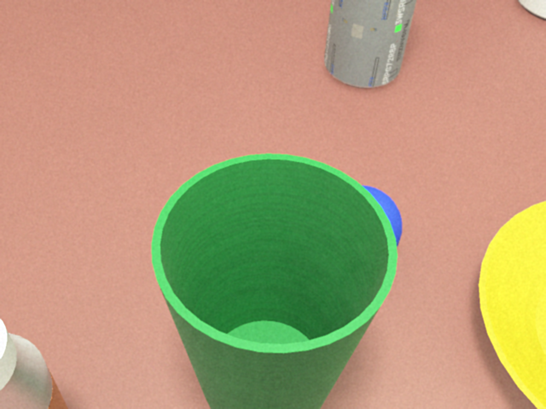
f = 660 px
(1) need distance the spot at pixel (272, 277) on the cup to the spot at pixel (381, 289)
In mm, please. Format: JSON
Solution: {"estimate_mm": 91}
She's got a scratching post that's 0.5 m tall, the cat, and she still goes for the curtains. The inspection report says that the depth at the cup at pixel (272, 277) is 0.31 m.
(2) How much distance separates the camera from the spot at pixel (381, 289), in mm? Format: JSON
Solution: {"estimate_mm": 224}
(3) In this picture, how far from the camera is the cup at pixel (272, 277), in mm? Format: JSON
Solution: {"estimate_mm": 310}
